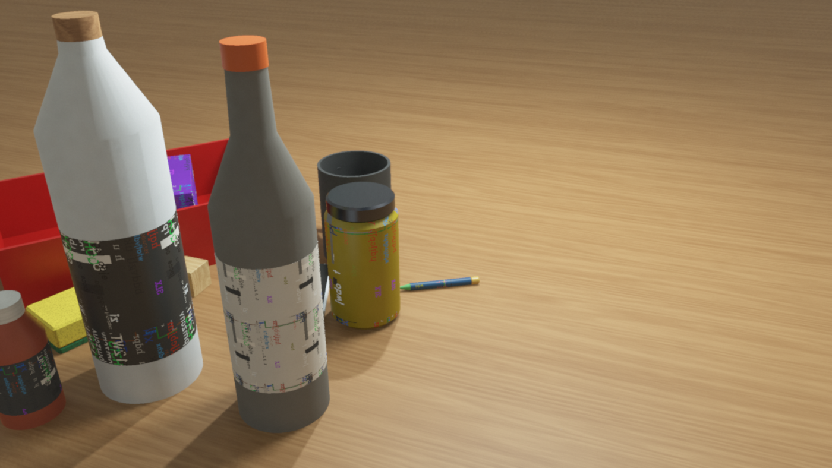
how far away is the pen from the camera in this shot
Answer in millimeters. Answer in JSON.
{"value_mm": 763}

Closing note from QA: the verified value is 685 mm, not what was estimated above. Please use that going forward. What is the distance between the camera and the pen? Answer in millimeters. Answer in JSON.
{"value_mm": 685}

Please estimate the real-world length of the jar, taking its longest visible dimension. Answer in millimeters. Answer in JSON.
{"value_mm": 127}

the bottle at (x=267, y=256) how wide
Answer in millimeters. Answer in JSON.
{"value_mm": 66}

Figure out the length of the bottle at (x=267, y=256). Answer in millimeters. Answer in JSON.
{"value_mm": 274}

